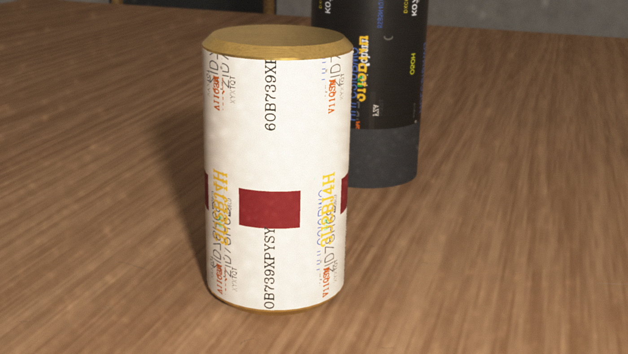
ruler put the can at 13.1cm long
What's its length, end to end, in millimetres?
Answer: 131 mm
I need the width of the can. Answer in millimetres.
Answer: ~64 mm
